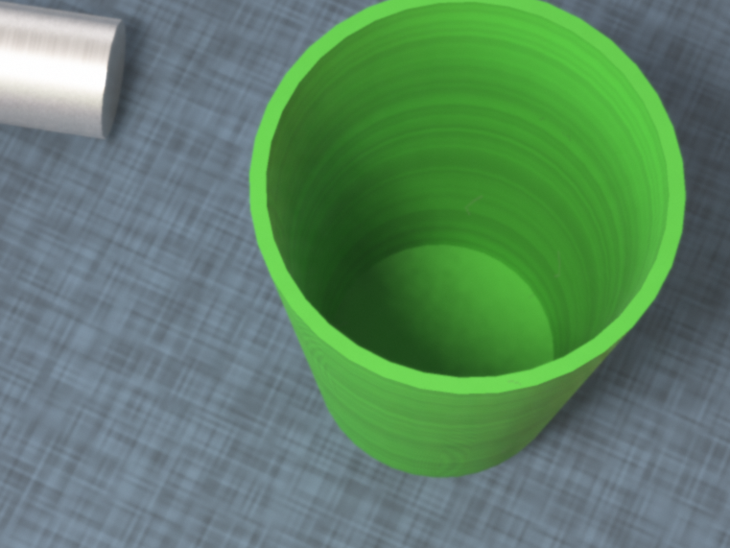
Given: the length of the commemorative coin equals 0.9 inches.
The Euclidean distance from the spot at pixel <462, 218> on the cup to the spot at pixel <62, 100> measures 3.6 inches.
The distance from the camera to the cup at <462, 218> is 21.1 inches.
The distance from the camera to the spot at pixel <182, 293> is 21.6 inches.
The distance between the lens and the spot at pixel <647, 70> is 22.4 inches.
